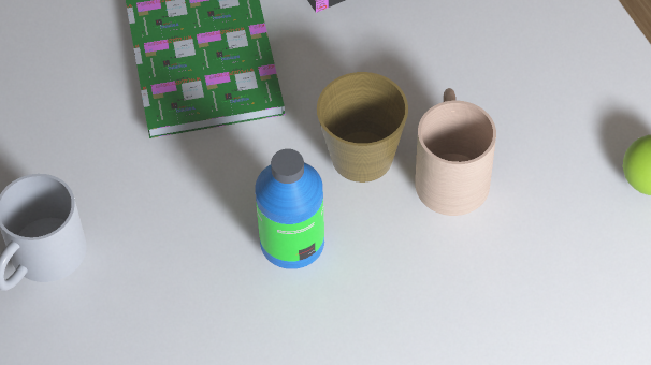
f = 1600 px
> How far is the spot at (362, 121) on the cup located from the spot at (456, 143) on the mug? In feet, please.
0.3ft.
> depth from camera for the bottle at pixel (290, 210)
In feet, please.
4.8ft.
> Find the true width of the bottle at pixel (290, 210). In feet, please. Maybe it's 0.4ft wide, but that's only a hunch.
0.2ft.
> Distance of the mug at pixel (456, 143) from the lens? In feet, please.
5.3ft.
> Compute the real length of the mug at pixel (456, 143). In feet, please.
0.4ft.
